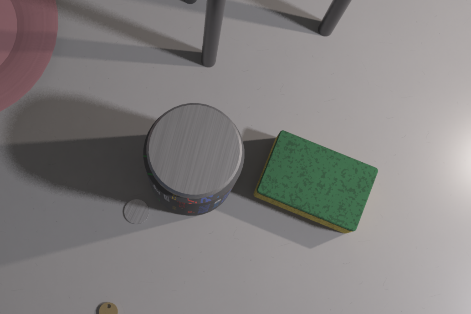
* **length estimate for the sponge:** 10.1 centimetres
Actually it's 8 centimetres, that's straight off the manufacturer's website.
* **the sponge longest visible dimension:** 8 centimetres
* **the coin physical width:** 1.9 centimetres
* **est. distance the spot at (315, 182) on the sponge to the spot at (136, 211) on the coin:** 14.1 centimetres
